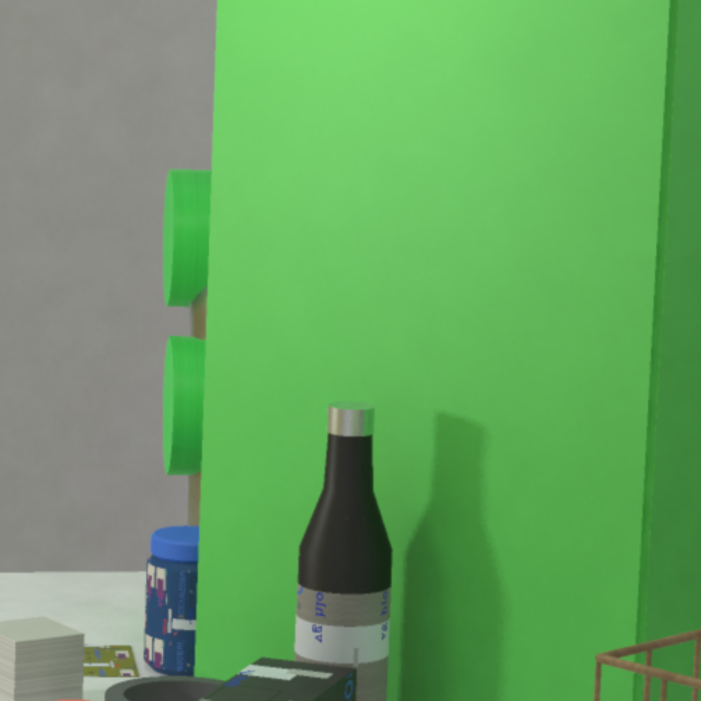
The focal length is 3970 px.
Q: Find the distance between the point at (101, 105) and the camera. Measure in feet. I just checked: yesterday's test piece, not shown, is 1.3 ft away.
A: 19.2
